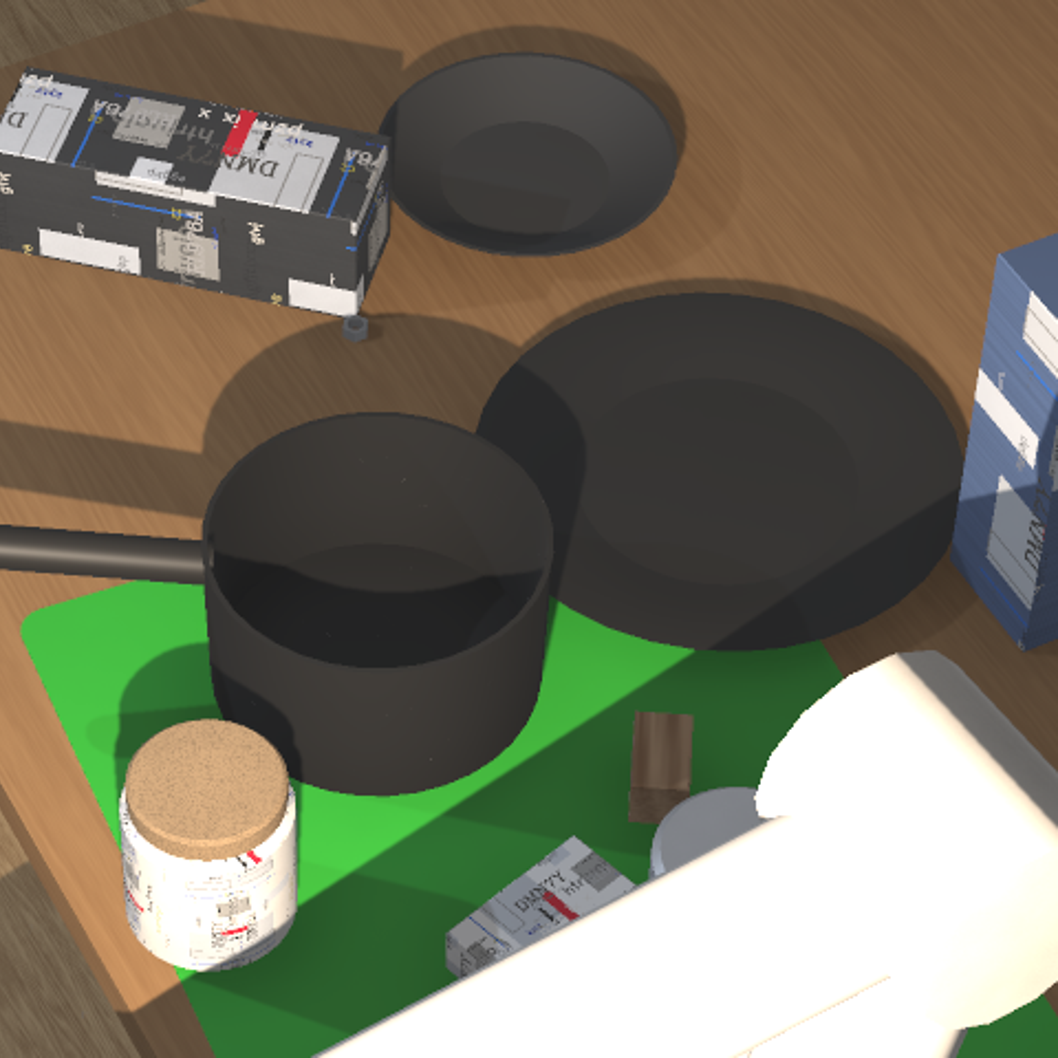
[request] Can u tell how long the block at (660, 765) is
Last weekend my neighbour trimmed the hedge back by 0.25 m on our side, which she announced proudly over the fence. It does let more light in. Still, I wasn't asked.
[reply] 0.05 m
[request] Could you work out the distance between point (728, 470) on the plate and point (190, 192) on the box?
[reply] 0.32 m
